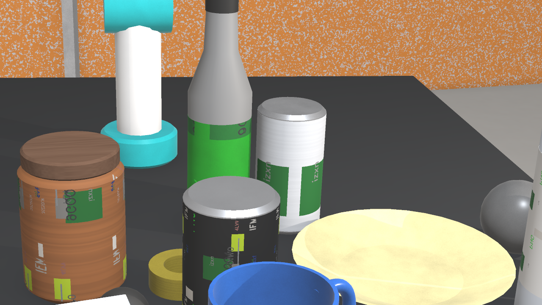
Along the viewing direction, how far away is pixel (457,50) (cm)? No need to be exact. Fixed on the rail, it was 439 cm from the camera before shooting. 439 cm
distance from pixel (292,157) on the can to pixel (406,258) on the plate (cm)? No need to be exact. 17 cm
